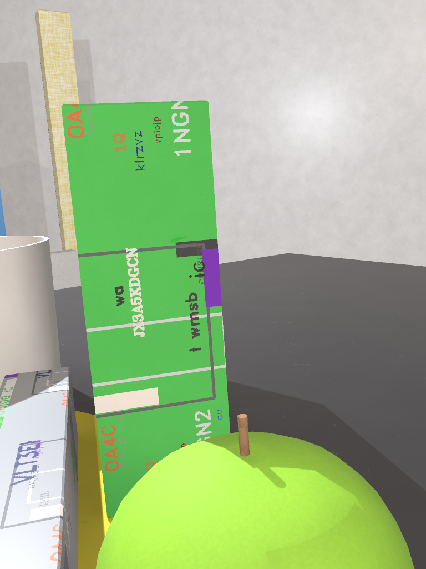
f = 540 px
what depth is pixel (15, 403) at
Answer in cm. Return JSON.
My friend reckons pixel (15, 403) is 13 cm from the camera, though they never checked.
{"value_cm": 27.1}
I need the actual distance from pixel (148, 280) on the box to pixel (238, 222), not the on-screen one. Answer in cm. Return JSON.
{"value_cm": 264.8}
